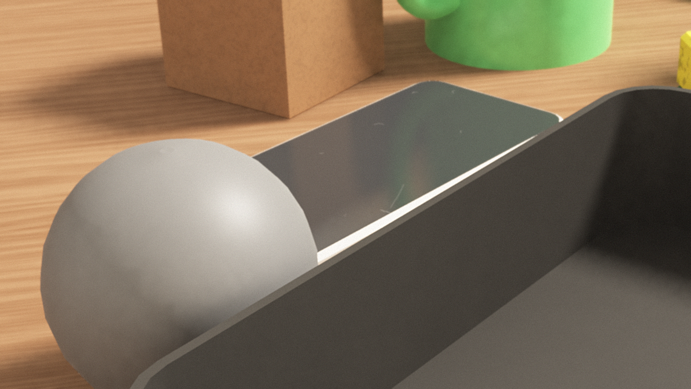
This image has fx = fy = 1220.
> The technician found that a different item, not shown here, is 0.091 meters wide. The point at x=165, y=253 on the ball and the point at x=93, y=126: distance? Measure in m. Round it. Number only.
0.22
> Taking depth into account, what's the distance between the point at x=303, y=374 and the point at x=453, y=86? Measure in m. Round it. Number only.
0.22
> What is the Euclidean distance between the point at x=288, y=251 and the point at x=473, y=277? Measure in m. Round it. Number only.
0.06
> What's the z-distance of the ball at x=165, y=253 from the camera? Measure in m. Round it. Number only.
0.26
